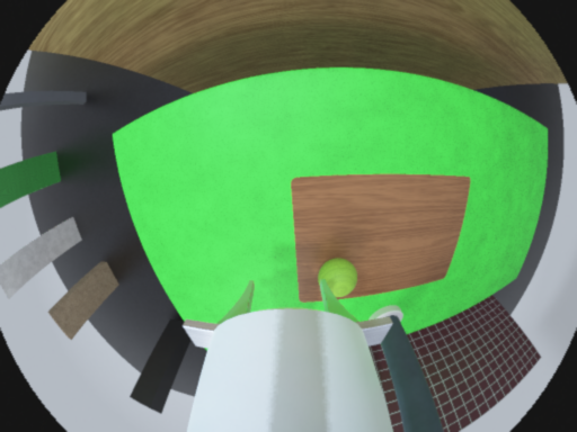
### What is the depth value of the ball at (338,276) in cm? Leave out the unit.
27.4

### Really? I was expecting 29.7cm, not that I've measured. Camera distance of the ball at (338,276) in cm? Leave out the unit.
27.4

